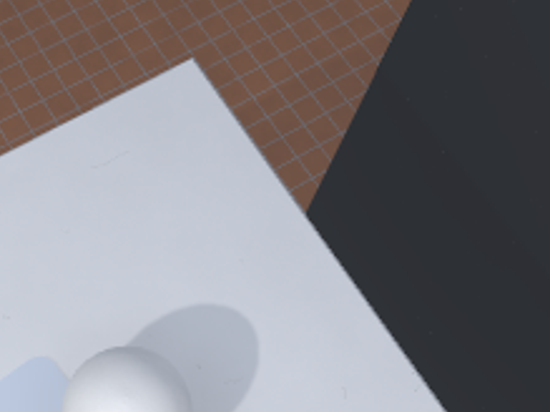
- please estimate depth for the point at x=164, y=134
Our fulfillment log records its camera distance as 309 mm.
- The depth is 309 mm.
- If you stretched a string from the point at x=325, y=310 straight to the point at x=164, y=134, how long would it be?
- 98 mm
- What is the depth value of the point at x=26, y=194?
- 288 mm from the camera.
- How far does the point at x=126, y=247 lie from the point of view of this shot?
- It's 286 mm away.
